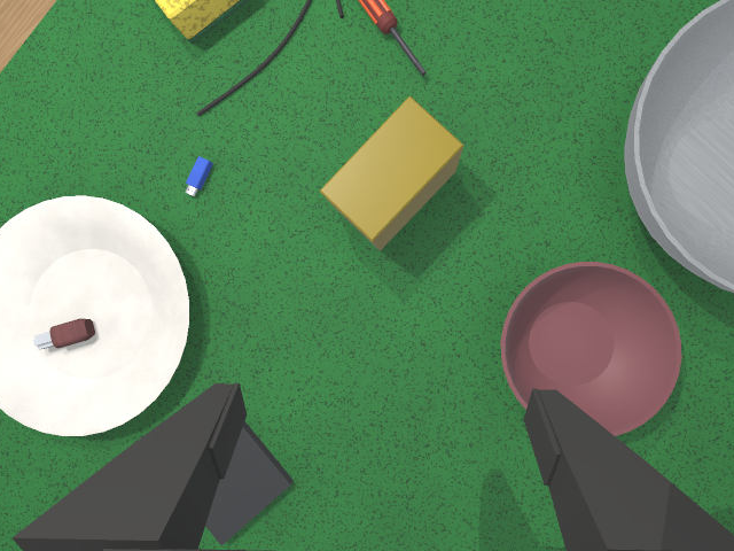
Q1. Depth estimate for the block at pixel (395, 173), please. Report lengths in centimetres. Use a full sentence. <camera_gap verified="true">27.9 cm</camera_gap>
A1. The block at pixel (395, 173) is at a depth of 27.9 cm.

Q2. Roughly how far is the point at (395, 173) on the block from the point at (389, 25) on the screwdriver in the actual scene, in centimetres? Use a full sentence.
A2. The Euclidean distance from the point at (395, 173) on the block to the point at (389, 25) on the screwdriver measures 14.1 cm.

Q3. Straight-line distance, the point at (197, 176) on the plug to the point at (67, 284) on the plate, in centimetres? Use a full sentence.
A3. A straight line from the point at (197, 176) on the plug to the point at (67, 284) on the plate would be 14.1 cm long.

